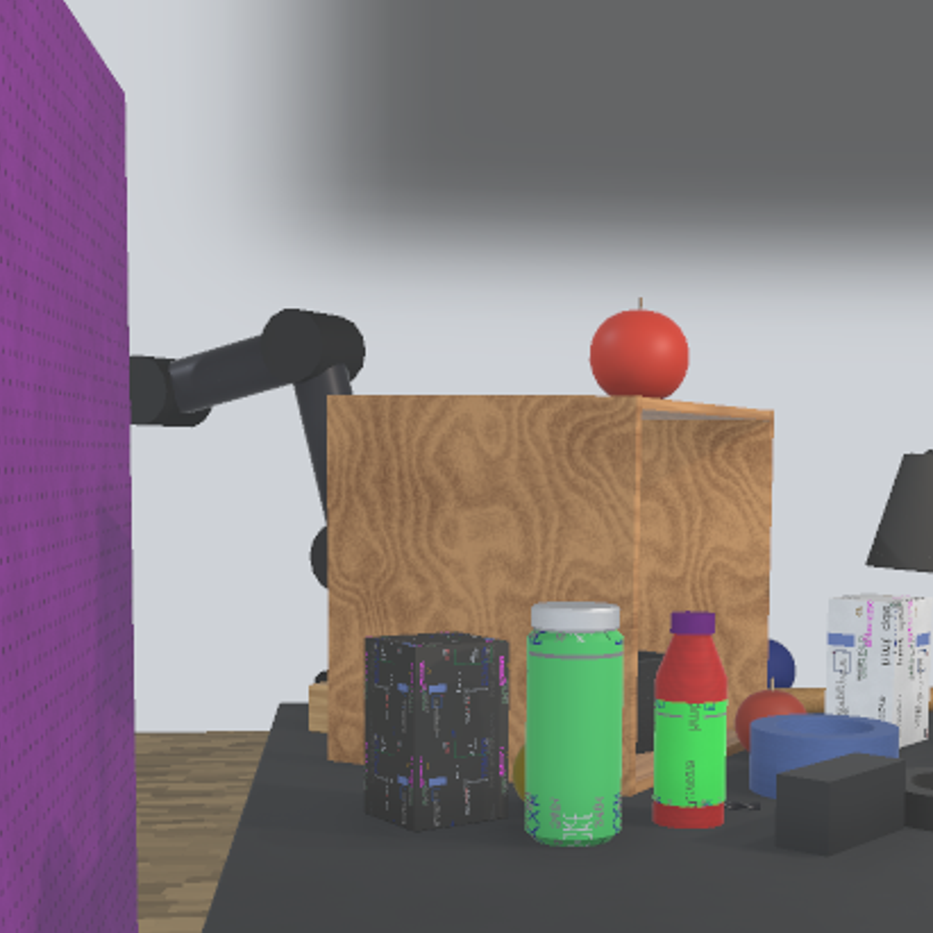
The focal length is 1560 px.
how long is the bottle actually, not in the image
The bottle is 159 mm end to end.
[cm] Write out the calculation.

True size = 15.9 cm (from the question)
There's nothing to calculate: the length is 15.9 cm.
